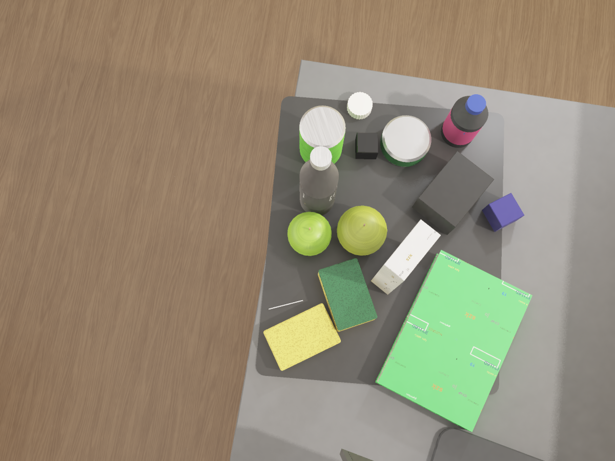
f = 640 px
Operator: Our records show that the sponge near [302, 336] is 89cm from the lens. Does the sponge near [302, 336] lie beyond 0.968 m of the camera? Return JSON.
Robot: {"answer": false}
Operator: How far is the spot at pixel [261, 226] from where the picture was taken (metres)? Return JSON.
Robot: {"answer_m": 1.714}
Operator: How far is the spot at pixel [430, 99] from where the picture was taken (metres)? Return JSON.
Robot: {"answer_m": 0.992}
